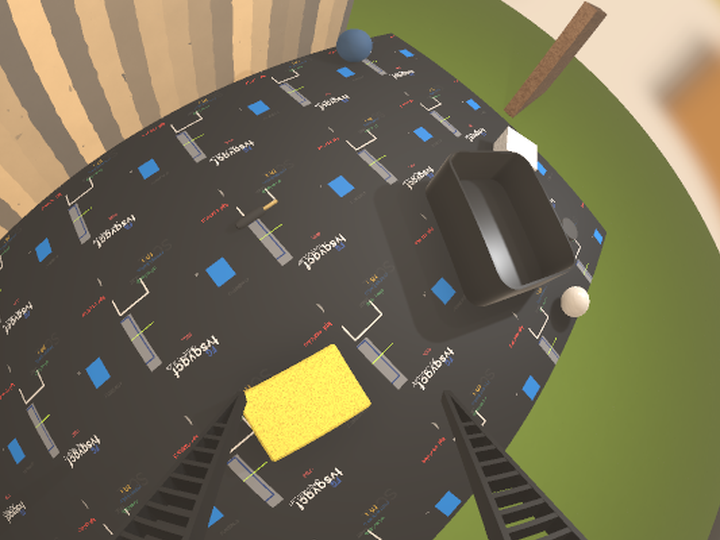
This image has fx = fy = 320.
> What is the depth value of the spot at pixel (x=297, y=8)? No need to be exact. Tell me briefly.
Along the camera's viewing axis, the spot at pixel (x=297, y=8) is 44 centimeters out.
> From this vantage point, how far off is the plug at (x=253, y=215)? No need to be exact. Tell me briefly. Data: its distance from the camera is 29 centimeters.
The camera is separated from the plug at (x=253, y=215) by 29 centimeters.
